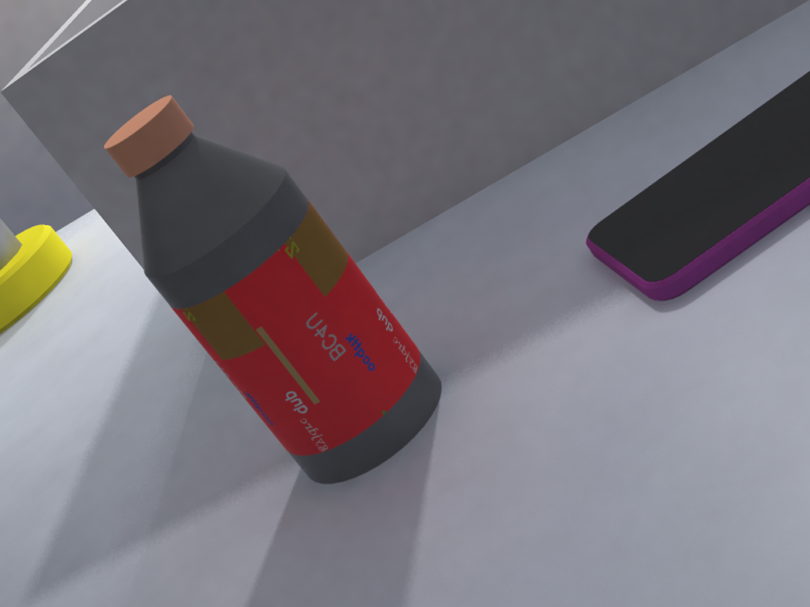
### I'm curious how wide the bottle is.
0.062m

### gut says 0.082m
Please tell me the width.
0.062m

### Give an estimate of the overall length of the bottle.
0.153m

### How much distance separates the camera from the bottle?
0.454m

